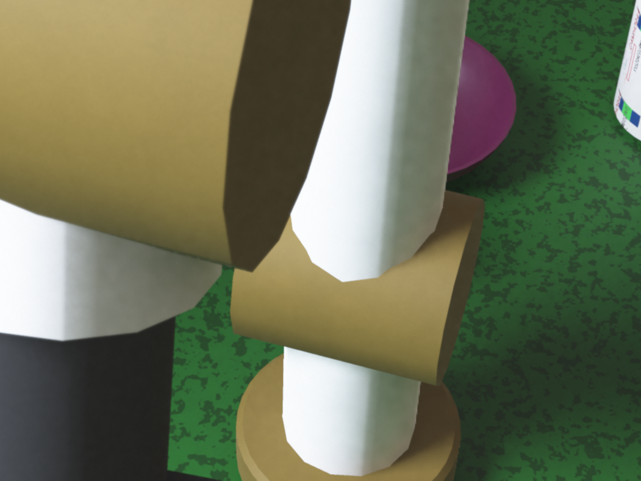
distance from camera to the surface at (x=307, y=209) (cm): 82
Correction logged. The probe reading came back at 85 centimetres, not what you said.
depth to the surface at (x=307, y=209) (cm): 85
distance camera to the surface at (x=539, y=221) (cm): 121
